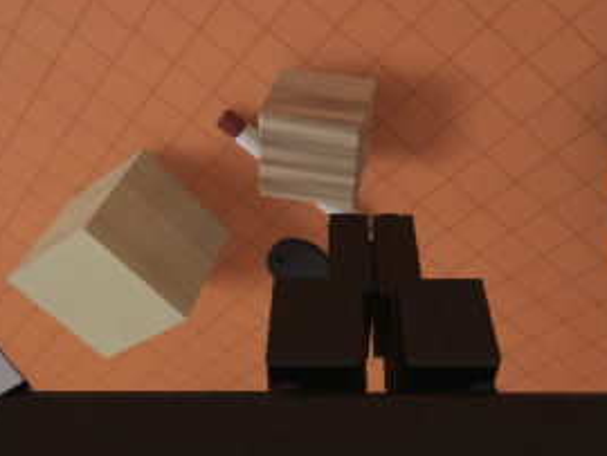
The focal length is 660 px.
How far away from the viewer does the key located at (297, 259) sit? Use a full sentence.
The key located at (297, 259) has a depth from the camera of 271 mm.
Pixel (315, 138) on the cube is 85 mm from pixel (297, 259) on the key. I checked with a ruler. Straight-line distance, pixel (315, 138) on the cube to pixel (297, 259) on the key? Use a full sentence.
The straight-line distance between pixel (315, 138) on the cube and pixel (297, 259) on the key is 85 mm.
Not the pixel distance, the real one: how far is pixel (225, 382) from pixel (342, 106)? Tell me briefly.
As the crow flies, pixel (225, 382) to pixel (342, 106) is 193 mm.
